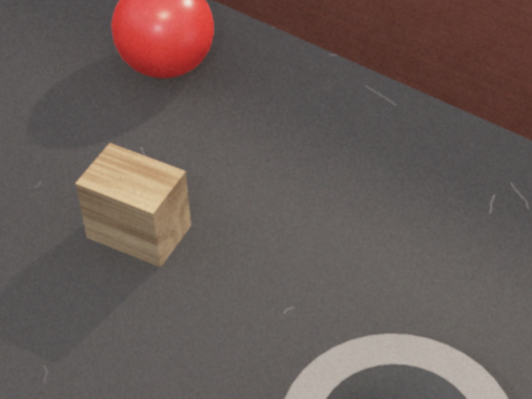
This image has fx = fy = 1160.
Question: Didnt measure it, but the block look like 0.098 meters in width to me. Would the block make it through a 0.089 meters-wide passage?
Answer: yes

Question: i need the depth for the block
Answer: ~0.63 meters

